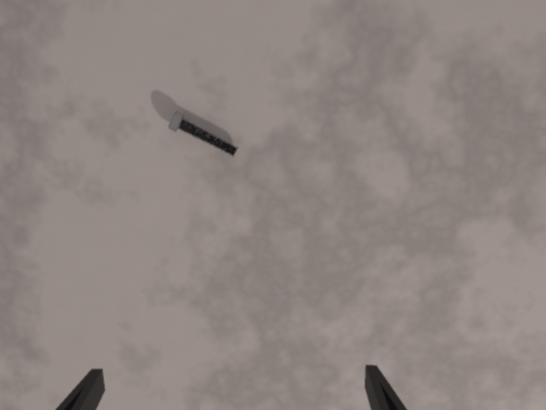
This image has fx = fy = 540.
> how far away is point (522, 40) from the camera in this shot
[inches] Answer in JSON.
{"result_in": 10}
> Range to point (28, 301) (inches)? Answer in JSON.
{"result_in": 11.1}
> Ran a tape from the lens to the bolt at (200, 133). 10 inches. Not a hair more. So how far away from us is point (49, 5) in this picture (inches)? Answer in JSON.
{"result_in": 9.7}
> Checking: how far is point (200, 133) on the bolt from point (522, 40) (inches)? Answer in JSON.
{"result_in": 6}
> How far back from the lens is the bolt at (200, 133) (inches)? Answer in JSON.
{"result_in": 10}
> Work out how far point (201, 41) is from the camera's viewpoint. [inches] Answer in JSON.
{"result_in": 9.9}
